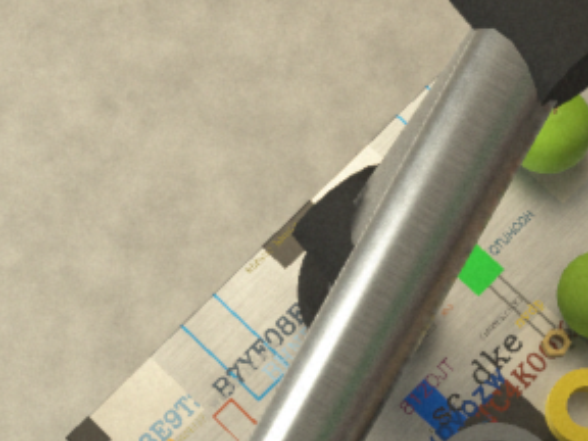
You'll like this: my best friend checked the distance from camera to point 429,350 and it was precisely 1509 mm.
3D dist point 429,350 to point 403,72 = 1077 mm
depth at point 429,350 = 1509 mm
